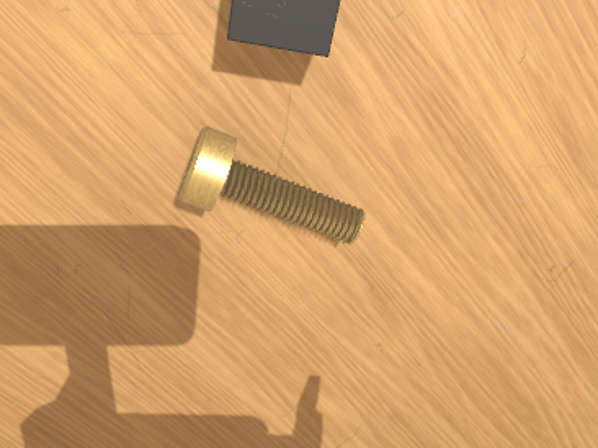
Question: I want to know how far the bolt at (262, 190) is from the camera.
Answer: 24.7 cm

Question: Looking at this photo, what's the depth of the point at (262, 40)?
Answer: 21 cm

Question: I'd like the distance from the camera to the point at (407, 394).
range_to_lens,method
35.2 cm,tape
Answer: 35.2 cm

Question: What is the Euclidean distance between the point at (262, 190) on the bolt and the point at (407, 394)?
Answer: 15.9 cm

